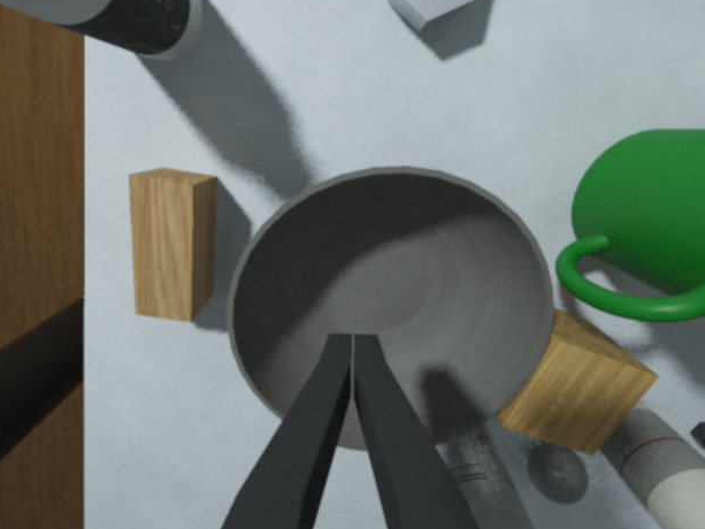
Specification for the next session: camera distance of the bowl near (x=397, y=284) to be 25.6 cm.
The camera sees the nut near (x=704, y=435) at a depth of 27.6 cm.
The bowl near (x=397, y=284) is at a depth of 23.1 cm.
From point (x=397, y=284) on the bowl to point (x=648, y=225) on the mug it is 12.9 cm.
